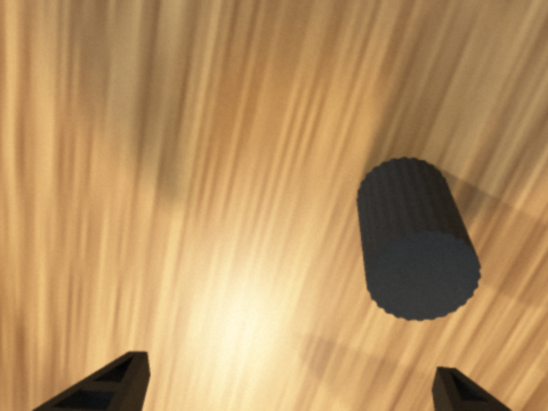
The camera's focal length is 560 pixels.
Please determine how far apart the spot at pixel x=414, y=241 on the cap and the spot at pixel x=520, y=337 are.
6 centimeters
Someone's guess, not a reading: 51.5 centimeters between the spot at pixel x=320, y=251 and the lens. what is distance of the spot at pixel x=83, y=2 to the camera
9.6 centimeters
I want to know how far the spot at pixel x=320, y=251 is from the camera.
11.8 centimeters
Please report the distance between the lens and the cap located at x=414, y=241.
8.5 centimeters
